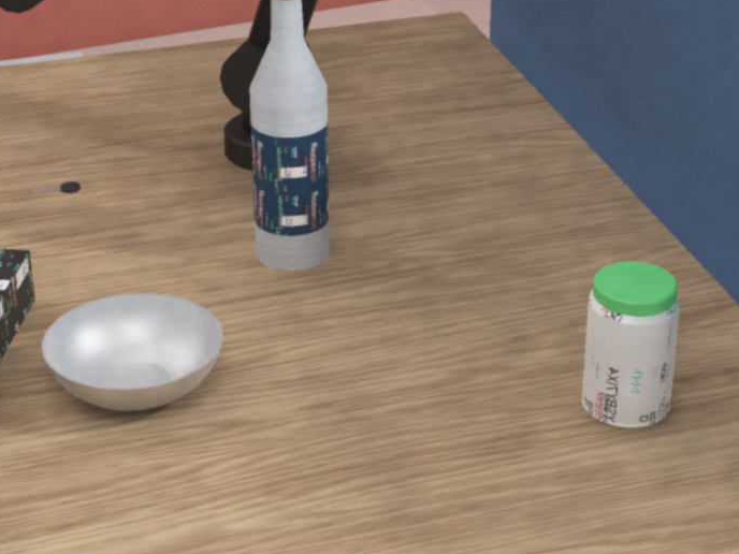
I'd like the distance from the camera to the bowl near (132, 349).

around 5.5 ft

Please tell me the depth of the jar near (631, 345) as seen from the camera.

around 5 ft

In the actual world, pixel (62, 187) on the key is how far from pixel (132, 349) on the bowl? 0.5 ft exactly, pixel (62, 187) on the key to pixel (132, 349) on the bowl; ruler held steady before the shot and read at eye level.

0.5 ft

